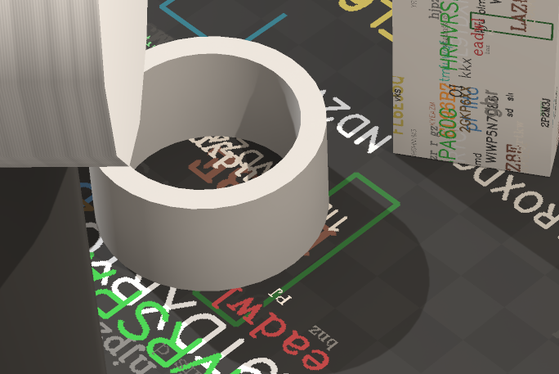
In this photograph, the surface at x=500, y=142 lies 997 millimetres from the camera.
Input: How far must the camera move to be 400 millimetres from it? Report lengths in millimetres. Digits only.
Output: 597
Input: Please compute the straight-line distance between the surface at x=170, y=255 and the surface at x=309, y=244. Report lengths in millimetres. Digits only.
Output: 52
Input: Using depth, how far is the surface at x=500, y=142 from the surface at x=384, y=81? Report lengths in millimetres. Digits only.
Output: 63
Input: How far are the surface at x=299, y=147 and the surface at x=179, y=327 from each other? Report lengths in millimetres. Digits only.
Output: 74
